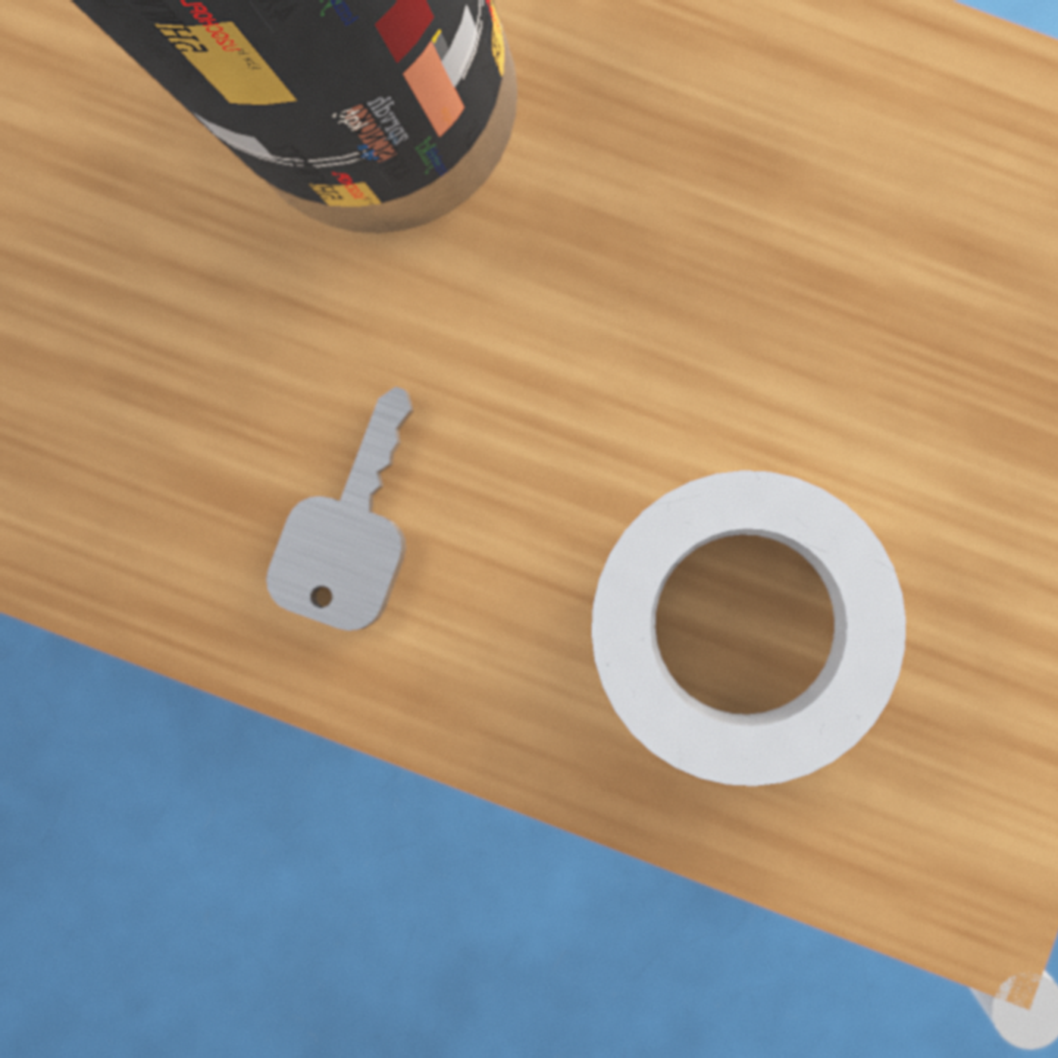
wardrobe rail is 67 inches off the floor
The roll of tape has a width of 2 inches.
